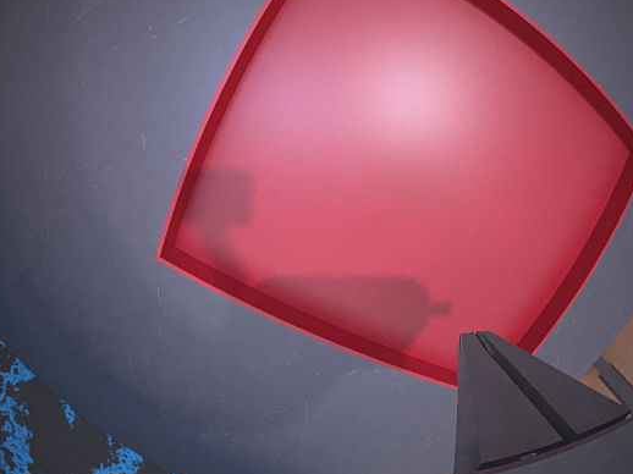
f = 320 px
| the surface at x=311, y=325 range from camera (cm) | 21.3 |
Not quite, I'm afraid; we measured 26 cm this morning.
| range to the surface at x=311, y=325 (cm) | 26 |
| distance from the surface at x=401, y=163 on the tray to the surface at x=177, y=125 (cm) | 18.1 |
